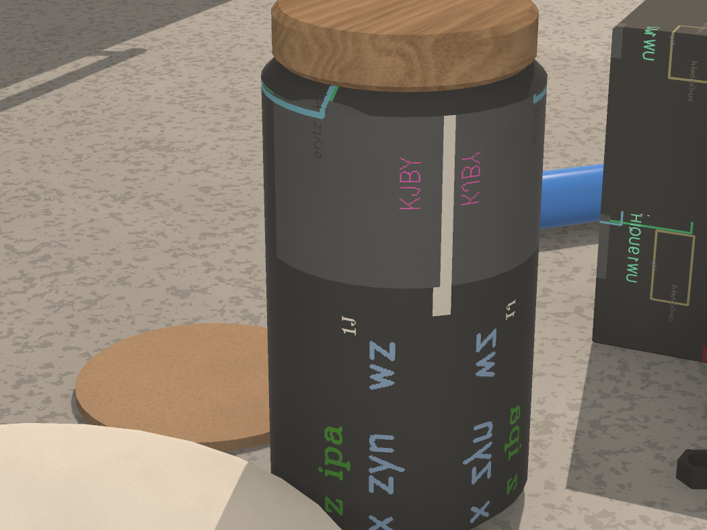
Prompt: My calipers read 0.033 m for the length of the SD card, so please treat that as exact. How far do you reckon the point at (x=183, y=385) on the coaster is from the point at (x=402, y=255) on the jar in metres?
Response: 0.149

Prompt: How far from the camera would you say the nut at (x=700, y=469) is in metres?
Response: 0.48

